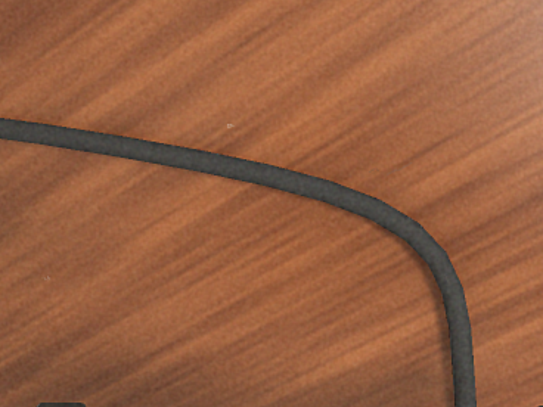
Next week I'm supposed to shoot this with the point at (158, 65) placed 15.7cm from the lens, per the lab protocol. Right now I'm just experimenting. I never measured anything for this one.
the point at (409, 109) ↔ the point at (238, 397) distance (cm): 8.3
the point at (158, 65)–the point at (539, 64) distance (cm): 8.2
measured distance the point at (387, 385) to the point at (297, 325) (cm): 2.6
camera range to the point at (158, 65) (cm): 14.2
